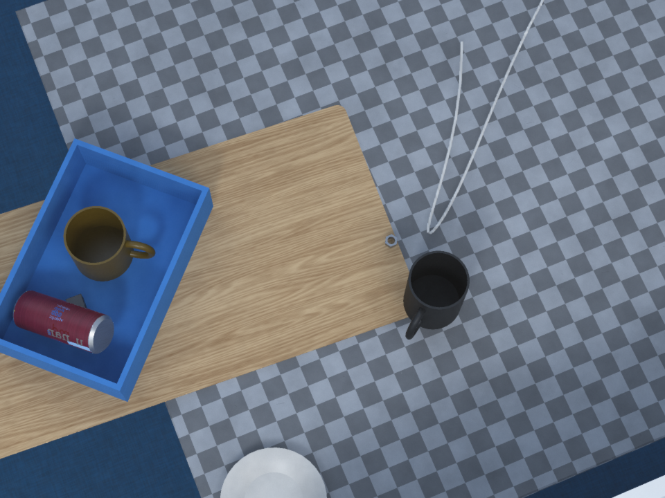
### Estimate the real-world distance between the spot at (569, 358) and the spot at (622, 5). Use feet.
roughly 1.8 feet

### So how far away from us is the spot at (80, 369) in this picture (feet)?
roughly 5.9 feet

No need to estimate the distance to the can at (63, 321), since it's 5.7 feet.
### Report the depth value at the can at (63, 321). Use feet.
5.7 feet

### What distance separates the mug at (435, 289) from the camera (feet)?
roughly 6 feet

